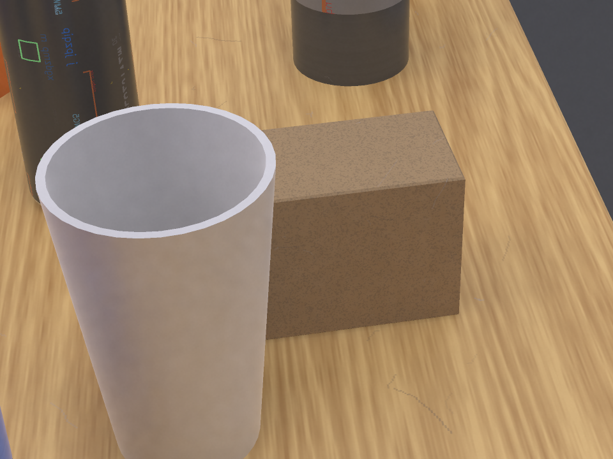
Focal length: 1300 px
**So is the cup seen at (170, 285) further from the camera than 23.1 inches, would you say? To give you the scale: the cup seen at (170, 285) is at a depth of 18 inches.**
no

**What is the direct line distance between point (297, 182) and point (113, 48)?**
5.2 inches

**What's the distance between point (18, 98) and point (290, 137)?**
5.8 inches

